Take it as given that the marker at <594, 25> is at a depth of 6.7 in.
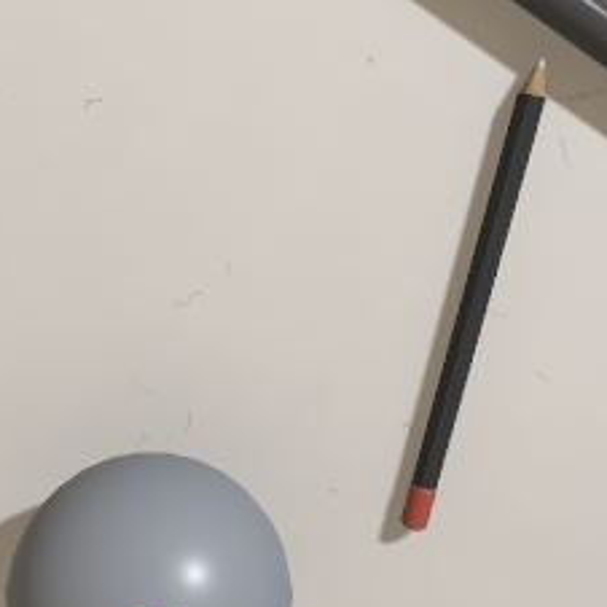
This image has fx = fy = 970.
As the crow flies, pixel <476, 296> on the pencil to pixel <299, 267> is 1.3 in.
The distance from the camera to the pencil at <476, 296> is 7.2 in.
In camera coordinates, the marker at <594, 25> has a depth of 6.7 in.
